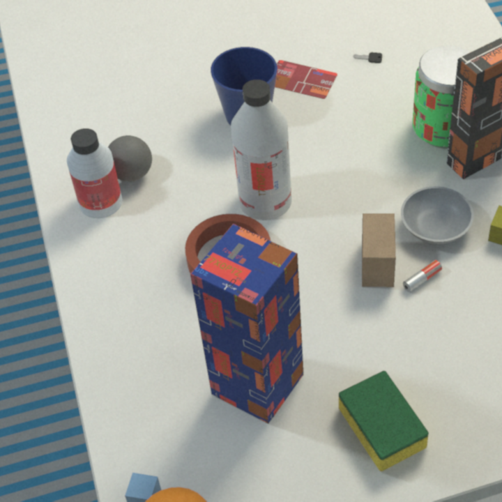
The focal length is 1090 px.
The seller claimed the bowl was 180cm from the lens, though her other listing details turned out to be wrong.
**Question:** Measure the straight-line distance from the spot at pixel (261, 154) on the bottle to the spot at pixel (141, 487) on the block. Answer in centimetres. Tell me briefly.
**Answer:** The distance is about 39.2cm.

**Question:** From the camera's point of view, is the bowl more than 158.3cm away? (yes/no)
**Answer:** no

